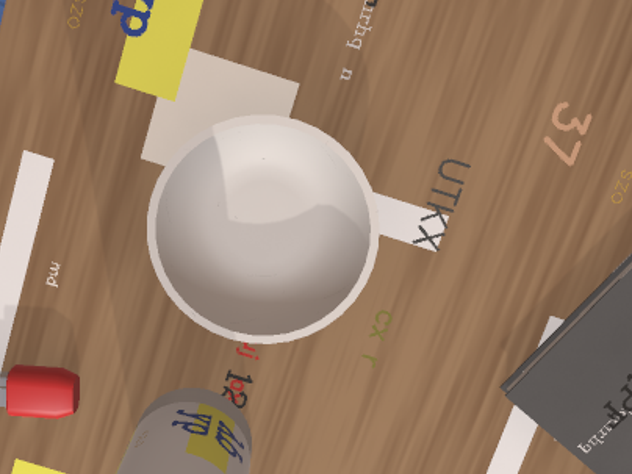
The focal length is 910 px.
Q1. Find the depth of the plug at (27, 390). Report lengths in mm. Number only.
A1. 329

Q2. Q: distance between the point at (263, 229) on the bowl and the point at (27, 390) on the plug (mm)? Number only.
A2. 105

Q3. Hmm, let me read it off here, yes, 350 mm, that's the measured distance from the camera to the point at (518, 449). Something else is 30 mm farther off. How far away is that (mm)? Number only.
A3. 380

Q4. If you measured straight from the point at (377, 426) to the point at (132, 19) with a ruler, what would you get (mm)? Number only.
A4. 174

